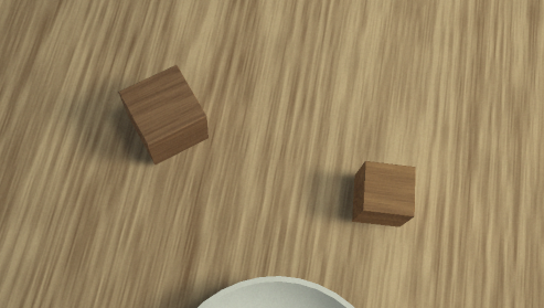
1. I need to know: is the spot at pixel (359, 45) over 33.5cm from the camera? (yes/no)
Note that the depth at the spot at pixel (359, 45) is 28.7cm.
no
